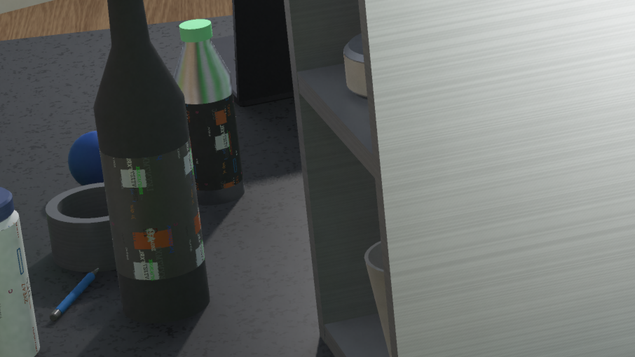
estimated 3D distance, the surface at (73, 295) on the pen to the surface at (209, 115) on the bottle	0.25 metres
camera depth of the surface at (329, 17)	1.69 metres
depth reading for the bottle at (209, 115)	2.06 metres
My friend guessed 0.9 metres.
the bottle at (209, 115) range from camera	2.06 metres
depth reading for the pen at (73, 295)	1.91 metres
